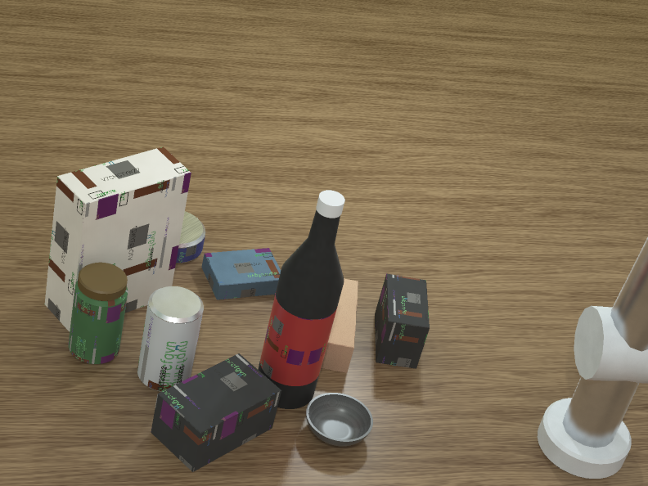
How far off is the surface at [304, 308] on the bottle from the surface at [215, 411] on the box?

0.16 m.

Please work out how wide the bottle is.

0.07 m.

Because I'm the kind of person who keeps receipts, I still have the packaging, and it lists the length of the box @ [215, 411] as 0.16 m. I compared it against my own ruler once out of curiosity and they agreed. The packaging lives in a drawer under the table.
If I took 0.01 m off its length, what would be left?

0.15 m.

